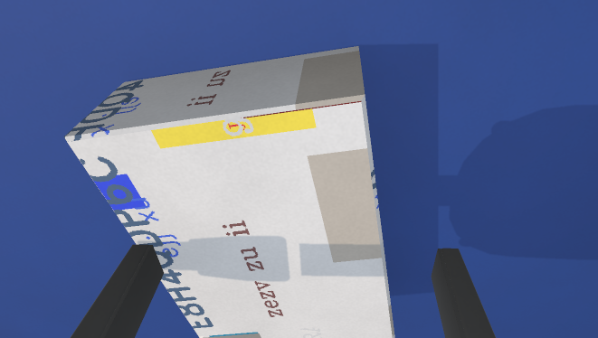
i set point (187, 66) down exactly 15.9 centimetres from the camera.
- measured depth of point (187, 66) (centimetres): 15.9
